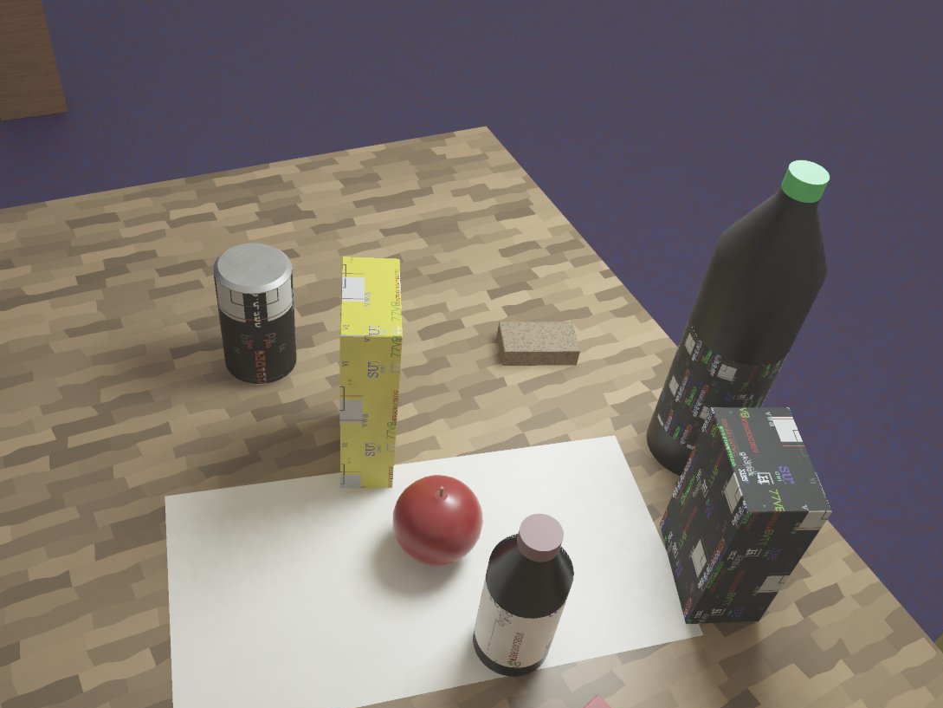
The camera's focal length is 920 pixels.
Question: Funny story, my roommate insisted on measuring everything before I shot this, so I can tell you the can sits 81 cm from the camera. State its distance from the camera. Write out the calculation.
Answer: Depth = 81.0 cm, as given
Answer: 81.0 cm
